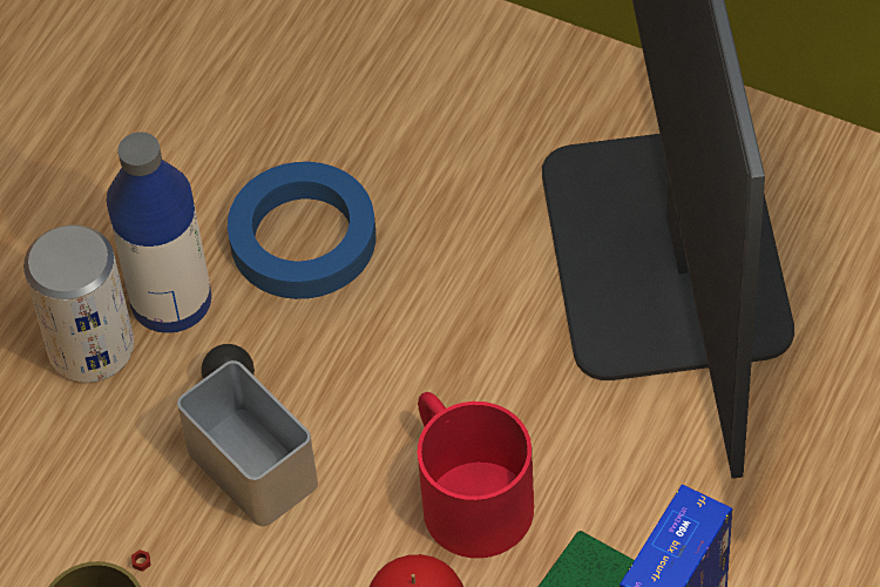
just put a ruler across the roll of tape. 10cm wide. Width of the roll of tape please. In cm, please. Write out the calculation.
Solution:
Physical size ≈ 10.0 cm (from the question)
Answer: 10.0 cm
